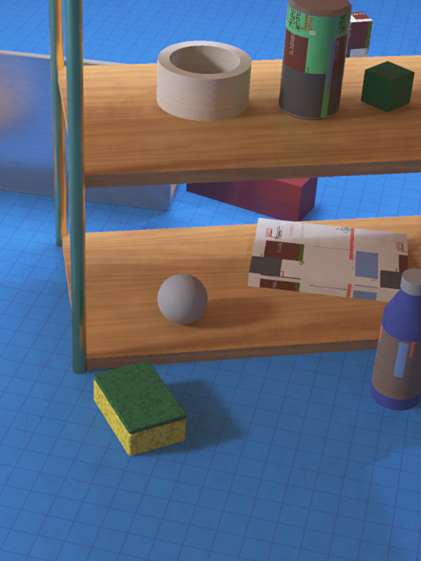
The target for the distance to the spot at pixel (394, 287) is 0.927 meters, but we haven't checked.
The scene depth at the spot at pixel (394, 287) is 1.358 meters.
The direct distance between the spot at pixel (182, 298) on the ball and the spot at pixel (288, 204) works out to 0.305 meters.
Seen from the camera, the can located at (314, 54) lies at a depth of 1.196 meters.
